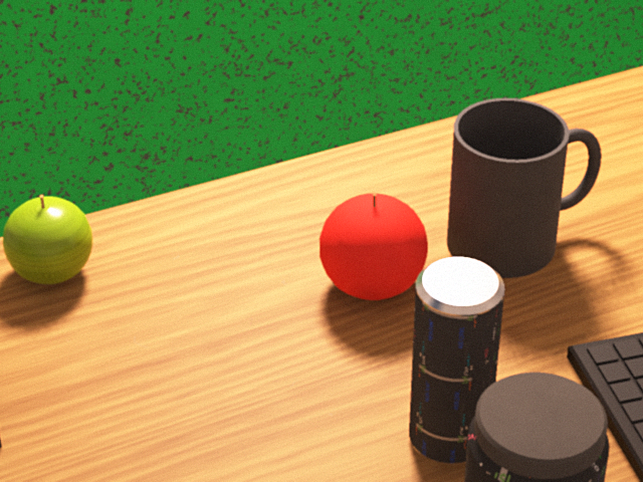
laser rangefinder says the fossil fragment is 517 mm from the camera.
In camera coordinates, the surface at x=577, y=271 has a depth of 1134 mm.
